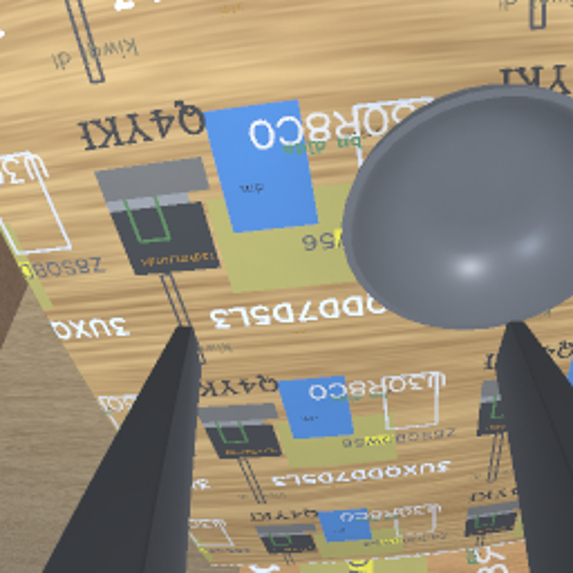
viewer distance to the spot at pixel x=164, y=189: 24cm
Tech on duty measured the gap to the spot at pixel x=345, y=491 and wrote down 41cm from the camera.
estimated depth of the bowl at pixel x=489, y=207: 24cm
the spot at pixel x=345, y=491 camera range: 41cm
